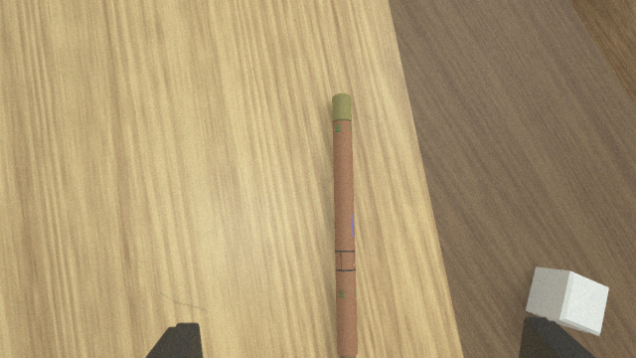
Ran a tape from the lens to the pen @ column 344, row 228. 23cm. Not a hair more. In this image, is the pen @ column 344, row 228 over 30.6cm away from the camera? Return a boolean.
False
